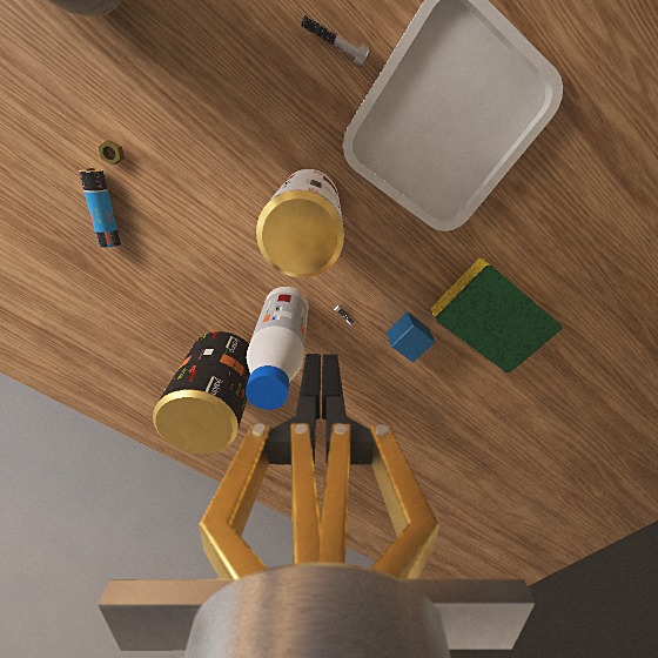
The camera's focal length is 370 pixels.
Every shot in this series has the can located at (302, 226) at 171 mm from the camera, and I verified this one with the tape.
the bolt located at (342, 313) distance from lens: 304 mm.
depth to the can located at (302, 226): 171 mm.
